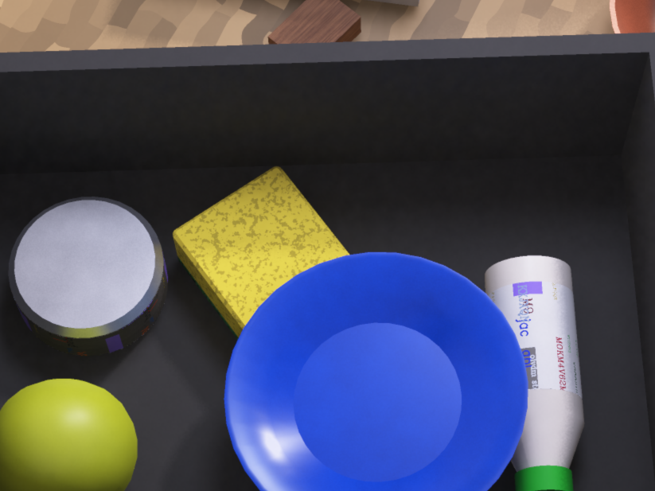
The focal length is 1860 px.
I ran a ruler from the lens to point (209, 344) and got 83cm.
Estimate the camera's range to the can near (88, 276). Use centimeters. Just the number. 81.4
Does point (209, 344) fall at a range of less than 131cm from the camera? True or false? True.
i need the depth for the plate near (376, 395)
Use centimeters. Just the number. 78.3
